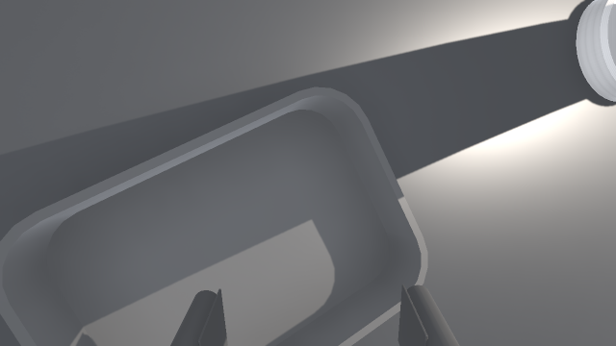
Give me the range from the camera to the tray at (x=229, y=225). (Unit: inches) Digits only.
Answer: 7.2
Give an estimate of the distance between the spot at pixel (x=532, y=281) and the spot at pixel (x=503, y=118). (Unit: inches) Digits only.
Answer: 4.9
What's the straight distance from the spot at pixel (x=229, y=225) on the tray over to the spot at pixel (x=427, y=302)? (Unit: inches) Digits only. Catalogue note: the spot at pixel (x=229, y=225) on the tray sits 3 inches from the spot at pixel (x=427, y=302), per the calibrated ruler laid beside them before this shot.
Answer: 3
